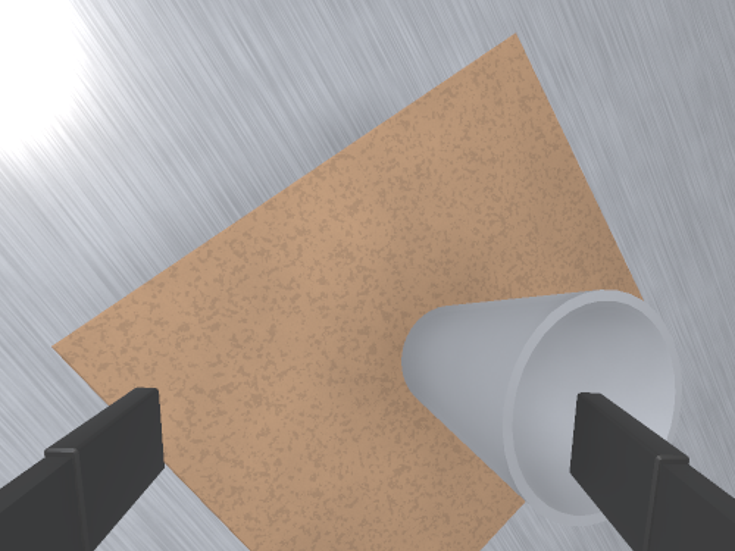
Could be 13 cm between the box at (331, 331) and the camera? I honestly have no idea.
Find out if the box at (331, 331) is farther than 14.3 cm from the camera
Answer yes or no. Yes.
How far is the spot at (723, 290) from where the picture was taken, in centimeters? 41.5 cm.
